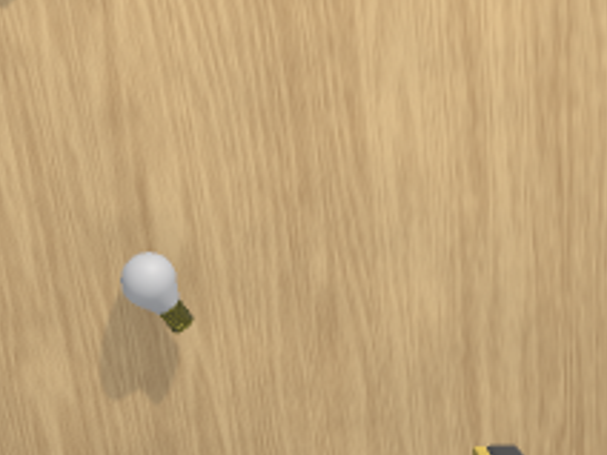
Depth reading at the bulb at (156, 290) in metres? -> Depth: 0.409m.
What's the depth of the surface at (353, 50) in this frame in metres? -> 0.414m, roughly.
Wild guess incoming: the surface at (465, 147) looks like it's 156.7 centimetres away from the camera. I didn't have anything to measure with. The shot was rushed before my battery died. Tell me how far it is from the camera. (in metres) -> 0.438m.
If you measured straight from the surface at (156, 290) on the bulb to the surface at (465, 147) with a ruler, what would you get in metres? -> About 0.173m apart.
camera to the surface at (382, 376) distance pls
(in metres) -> The depth is 0.472m.
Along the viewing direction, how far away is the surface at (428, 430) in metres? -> It's about 0.486m away.
